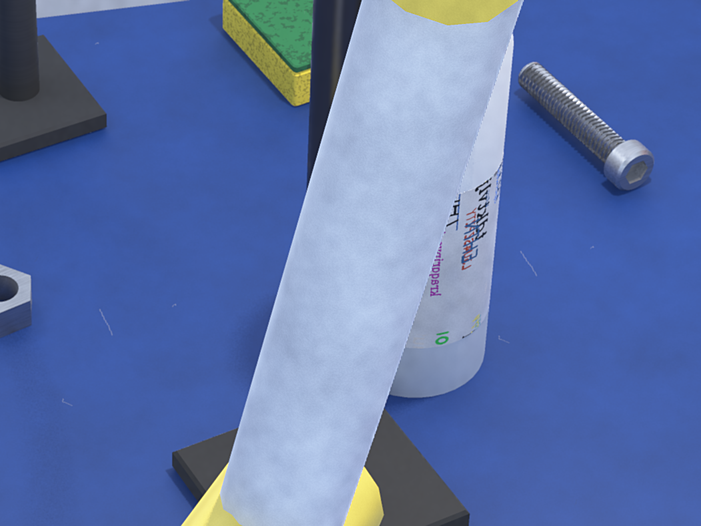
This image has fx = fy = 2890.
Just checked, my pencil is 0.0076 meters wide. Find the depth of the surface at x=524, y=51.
about 1.96 meters
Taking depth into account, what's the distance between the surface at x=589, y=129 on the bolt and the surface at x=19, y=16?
about 0.37 meters
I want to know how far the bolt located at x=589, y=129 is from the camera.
about 1.86 meters
